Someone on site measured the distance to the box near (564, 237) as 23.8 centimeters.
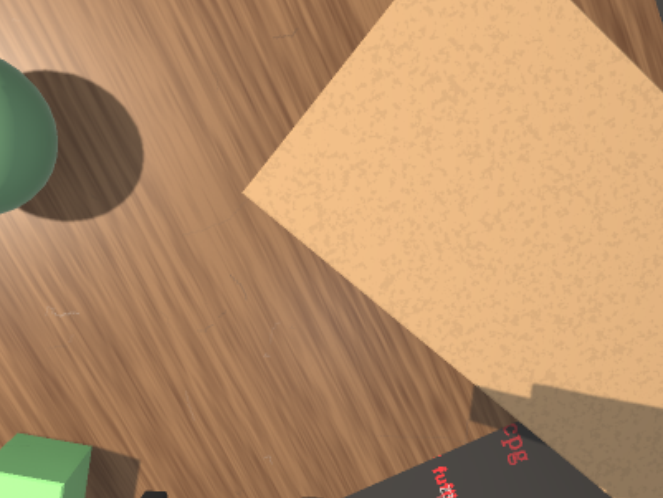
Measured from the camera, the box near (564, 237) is 23.8 centimeters away.
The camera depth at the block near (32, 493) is 22.5 centimeters.
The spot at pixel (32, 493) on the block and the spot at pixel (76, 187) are 13.3 centimeters apart.
